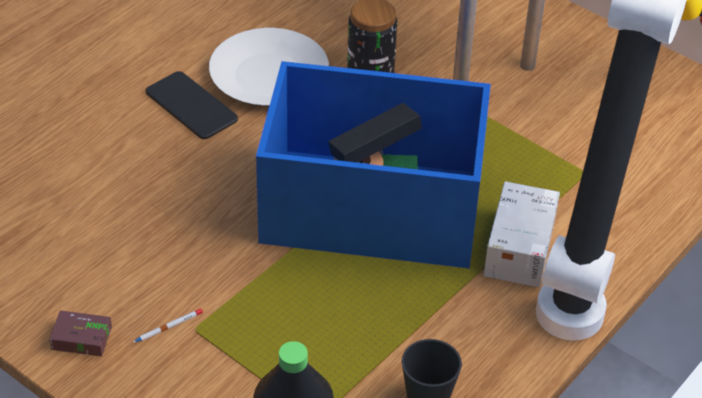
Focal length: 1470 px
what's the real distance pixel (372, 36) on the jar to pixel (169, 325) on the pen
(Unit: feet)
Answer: approximately 1.9 feet
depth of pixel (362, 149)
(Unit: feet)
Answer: approximately 6.7 feet
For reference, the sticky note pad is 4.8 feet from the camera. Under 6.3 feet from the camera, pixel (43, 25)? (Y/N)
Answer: N
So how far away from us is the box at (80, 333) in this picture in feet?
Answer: approximately 6.4 feet
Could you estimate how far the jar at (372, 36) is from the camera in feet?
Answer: approximately 7.4 feet
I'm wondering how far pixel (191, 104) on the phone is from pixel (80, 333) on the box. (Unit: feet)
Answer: approximately 1.6 feet
